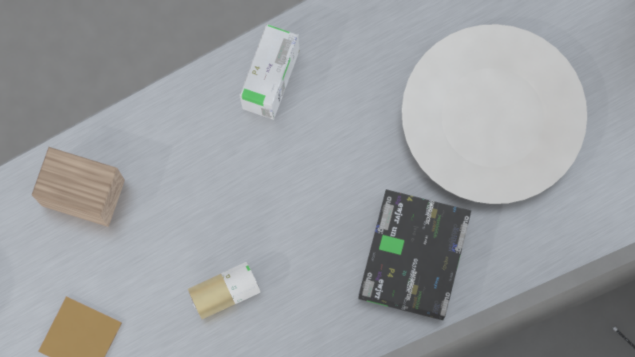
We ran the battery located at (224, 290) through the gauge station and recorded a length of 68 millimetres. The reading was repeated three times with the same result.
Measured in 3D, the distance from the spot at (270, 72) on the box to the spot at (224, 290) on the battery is 230 millimetres.
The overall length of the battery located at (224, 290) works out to 68 millimetres.
